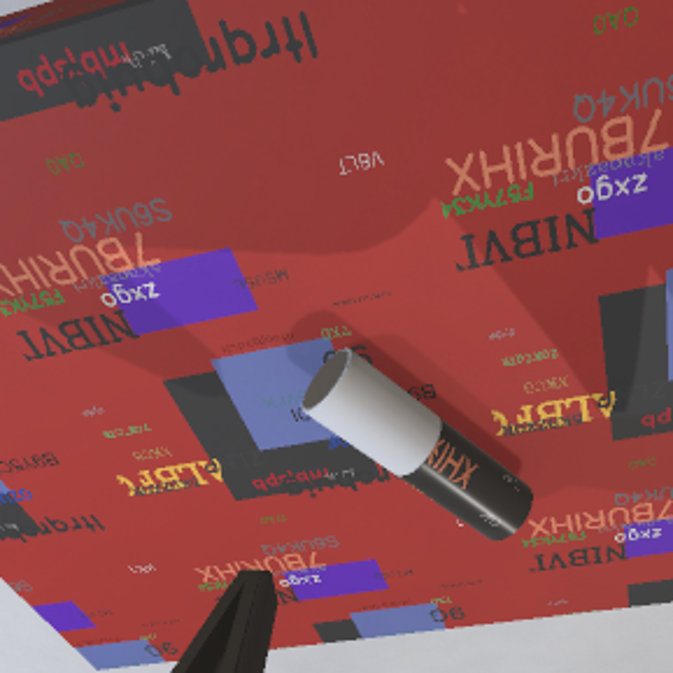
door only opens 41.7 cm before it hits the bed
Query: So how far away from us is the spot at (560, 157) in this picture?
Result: 11 cm
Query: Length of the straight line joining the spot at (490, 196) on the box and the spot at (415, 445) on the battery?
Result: 4.6 cm
